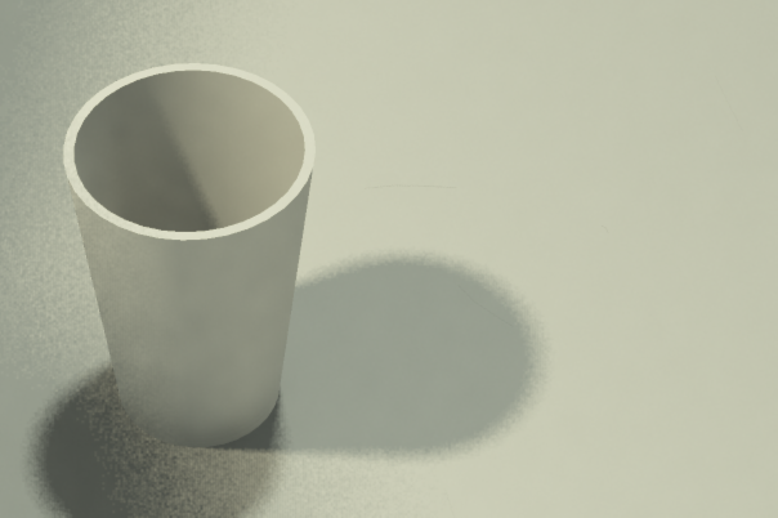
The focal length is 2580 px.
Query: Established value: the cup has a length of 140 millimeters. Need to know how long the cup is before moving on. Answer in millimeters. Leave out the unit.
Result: 140
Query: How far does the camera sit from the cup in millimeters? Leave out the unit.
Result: 865
